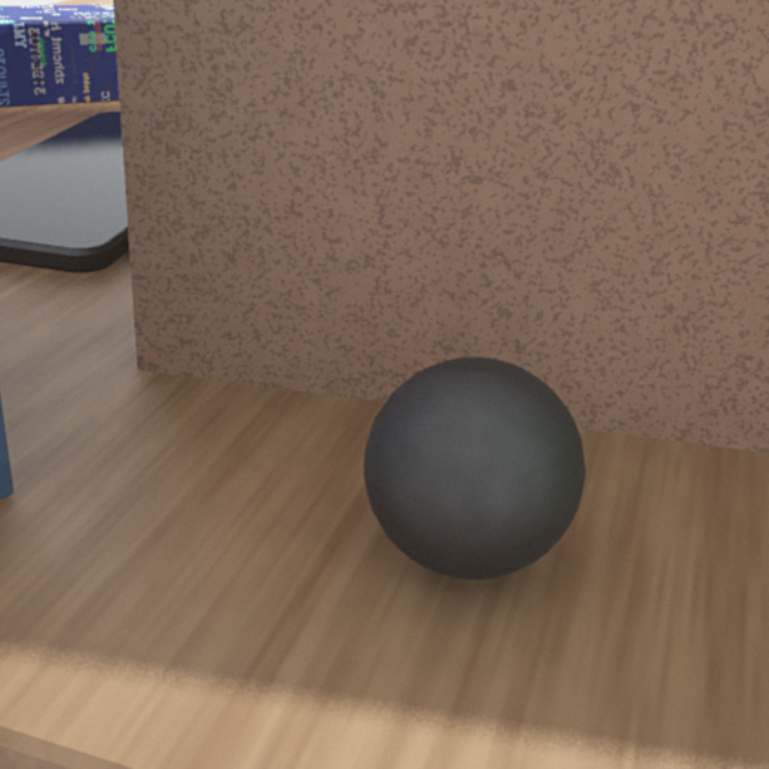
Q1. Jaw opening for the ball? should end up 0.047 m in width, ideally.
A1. 0.041 m

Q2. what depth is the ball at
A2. 0.179 m

